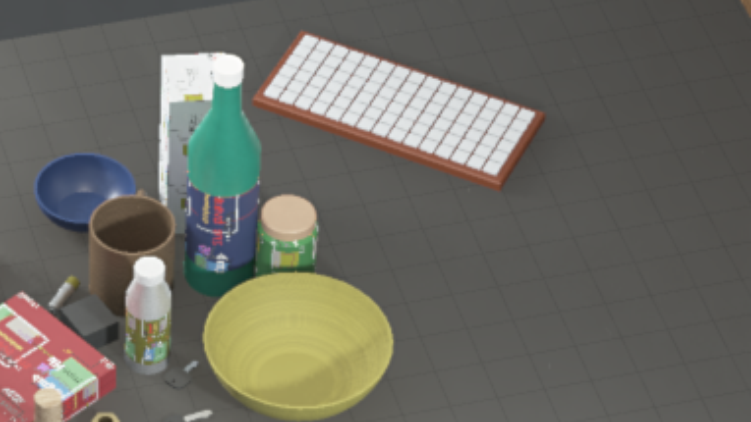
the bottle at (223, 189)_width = 0.07 meters
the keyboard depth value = 4.32 meters
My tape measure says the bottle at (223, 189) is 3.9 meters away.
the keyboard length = 0.29 meters
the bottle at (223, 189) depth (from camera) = 3.9 meters
